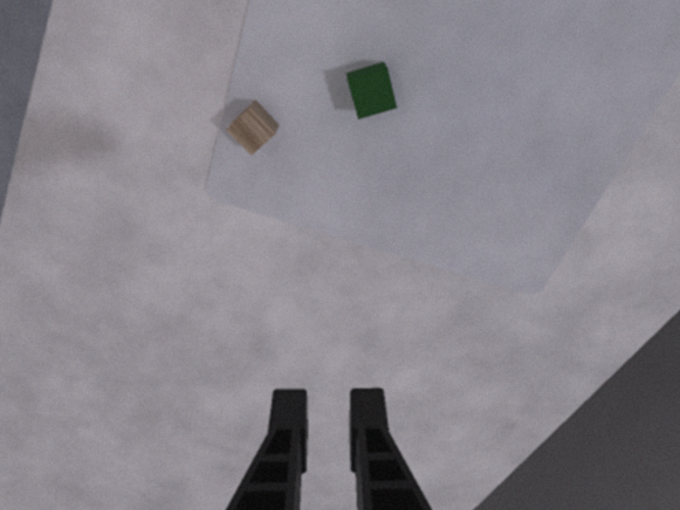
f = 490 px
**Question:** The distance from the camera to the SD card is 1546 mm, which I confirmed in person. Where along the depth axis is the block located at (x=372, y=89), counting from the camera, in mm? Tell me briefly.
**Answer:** About 337 mm.

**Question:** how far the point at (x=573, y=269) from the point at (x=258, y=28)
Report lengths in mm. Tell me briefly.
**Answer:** Roughly 342 mm in a straight line.

